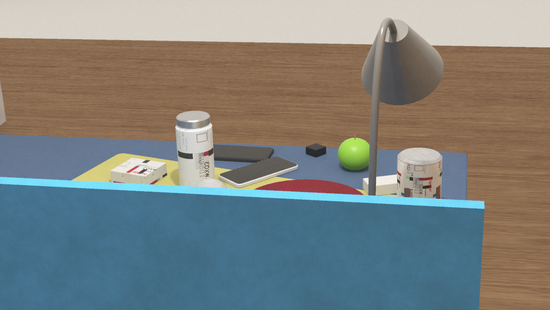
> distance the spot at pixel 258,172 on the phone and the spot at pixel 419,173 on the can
~36.8 centimeters
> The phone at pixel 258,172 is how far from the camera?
Approximately 173.9 centimeters.
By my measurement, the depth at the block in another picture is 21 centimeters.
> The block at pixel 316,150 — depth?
The camera is 181.8 centimeters from the block at pixel 316,150.
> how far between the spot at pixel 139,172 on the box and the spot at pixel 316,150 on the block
Approximately 35.7 centimeters.
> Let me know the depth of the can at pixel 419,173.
I'd estimate 148.7 centimeters.
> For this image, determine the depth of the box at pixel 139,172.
Depth: 170.9 centimeters.
